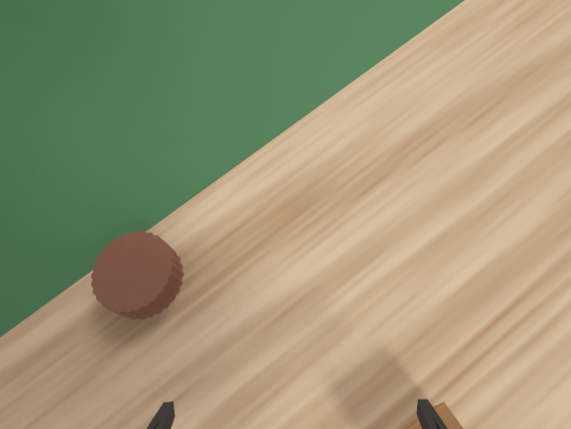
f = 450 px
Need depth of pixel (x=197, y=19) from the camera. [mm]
Seen from the camera, pixel (x=197, y=19) lies at a depth of 279 millimeters.
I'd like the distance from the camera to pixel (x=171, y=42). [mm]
The depth of pixel (x=171, y=42) is 273 millimeters.
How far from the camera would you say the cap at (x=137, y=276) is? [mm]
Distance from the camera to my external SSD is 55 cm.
The cap at (x=137, y=276) sits 192 millimeters from the camera.
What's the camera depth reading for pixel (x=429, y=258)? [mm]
The camera depth at pixel (x=429, y=258) is 187 millimeters.
